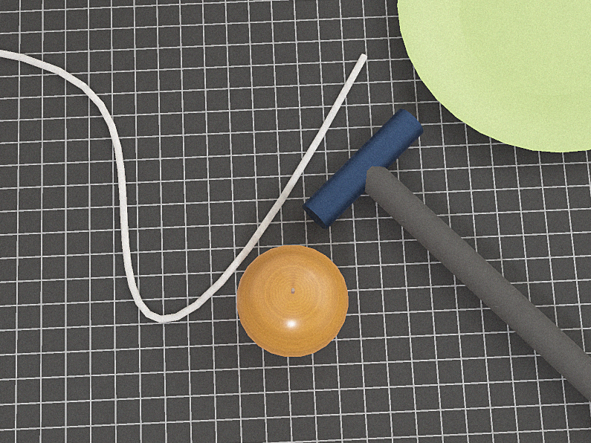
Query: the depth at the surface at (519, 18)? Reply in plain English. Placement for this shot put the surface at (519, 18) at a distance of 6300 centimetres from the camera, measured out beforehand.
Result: About 85.5 centimetres, going by the photo. Is 6300 centimetres a typo?
